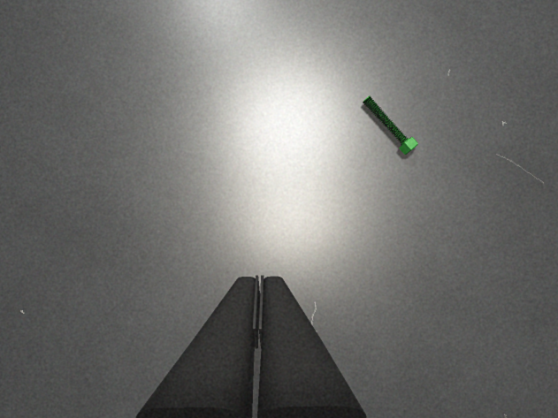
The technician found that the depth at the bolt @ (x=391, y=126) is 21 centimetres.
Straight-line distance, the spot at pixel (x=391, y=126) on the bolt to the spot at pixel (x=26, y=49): 21.7 centimetres.
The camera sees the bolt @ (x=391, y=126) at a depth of 21 centimetres.
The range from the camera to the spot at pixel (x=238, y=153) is 21.3 centimetres.
